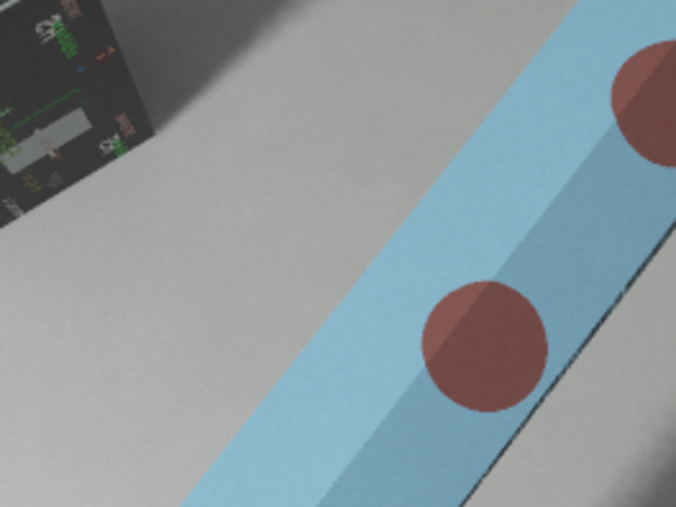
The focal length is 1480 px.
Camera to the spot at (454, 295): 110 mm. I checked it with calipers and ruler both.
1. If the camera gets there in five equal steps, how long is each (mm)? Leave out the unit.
22
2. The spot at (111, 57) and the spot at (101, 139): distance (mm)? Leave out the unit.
48
